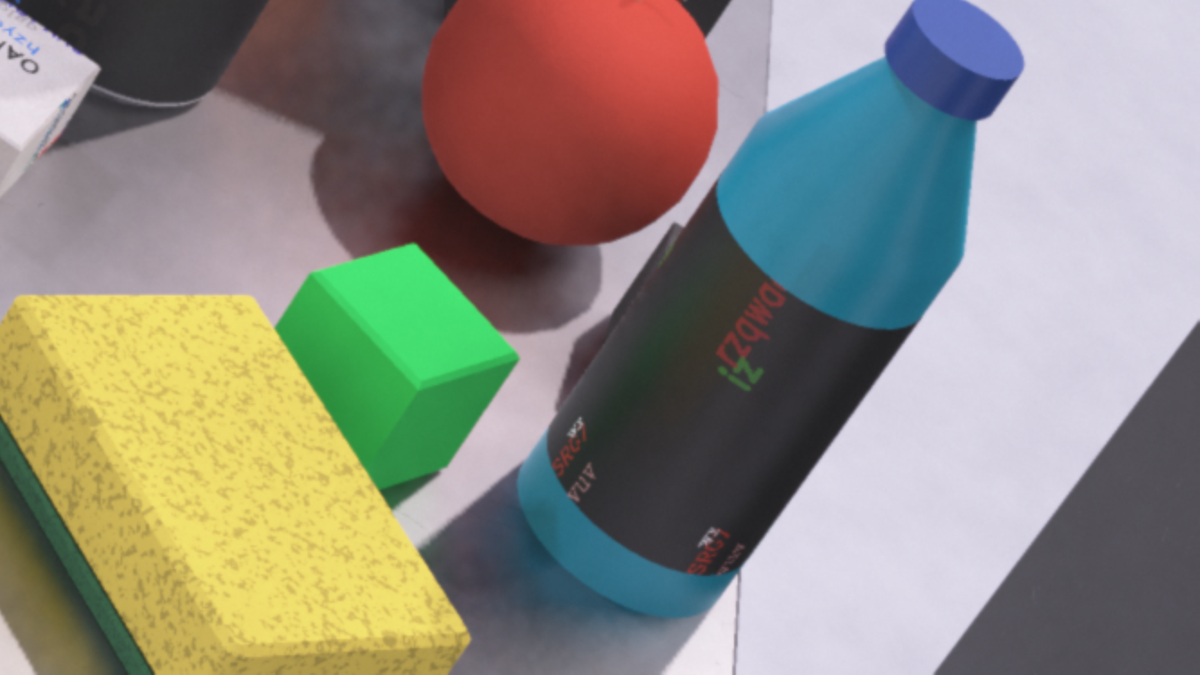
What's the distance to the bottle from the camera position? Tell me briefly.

The bottle sits about 1.34 meters away.

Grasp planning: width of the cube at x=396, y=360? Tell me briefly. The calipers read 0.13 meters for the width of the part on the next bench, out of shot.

Somewhere near 0.04 meters.

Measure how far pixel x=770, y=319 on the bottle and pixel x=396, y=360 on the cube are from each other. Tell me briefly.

That's roughly 0.09 meters.

